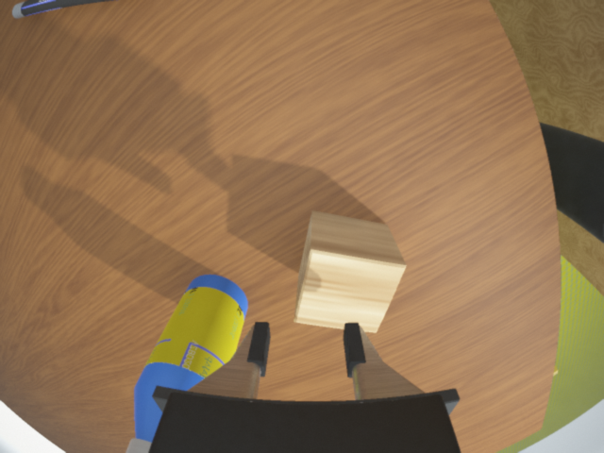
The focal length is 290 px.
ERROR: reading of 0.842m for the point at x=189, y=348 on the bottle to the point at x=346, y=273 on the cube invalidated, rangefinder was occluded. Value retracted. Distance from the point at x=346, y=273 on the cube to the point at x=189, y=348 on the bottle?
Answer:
The point at x=189, y=348 on the bottle and the point at x=346, y=273 on the cube are 0.094m apart.
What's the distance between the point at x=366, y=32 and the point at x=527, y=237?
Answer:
As the crow flies, the point at x=366, y=32 to the point at x=527, y=237 is 0.184m.
